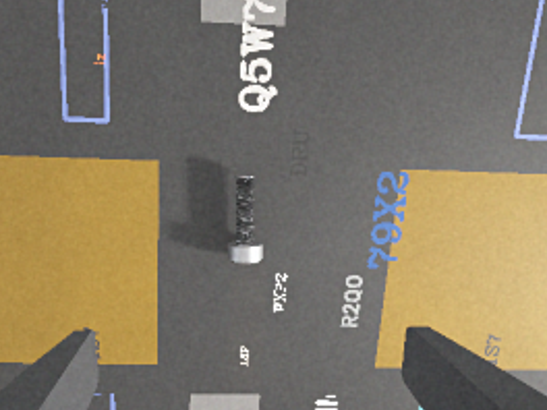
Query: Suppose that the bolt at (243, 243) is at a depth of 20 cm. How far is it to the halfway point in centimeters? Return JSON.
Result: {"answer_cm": 10}
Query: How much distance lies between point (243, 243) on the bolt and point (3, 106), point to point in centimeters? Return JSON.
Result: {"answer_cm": 11.8}
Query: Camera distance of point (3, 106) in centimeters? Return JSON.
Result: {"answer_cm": 18.5}
